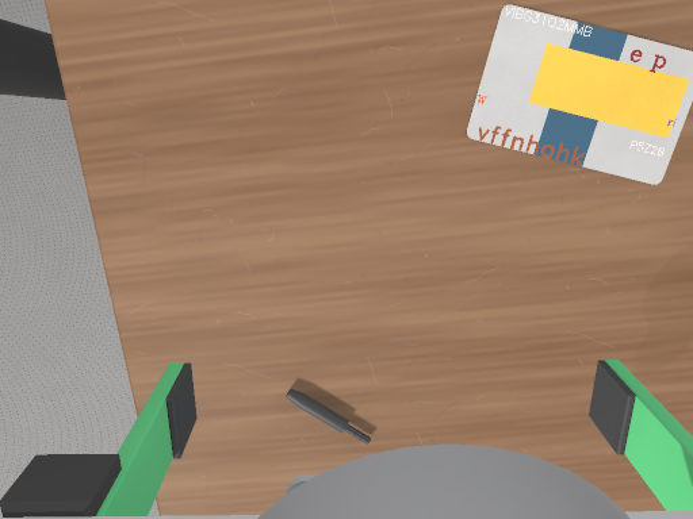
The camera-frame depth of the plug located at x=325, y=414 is 25.7 centimeters.
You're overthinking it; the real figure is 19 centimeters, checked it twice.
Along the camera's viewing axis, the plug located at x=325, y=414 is 19 centimeters out.
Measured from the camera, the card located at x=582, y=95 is 16.6 centimeters away.
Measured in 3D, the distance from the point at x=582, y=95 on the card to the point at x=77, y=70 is 15.6 centimeters.
